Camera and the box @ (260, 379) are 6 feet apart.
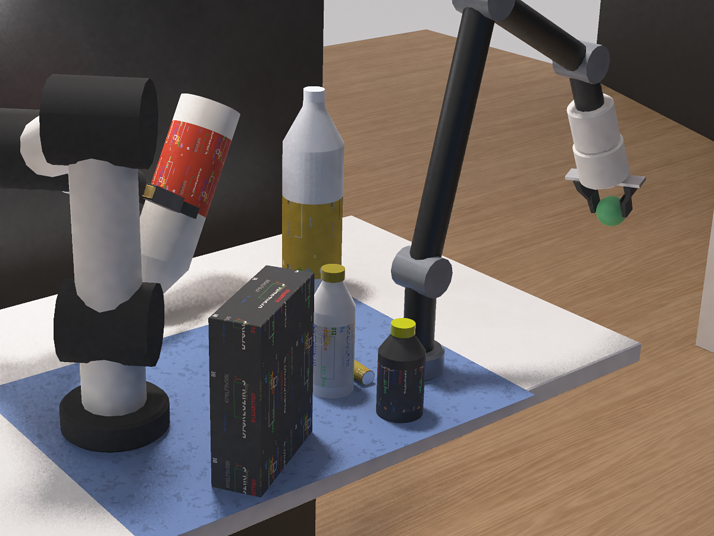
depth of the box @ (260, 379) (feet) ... 6
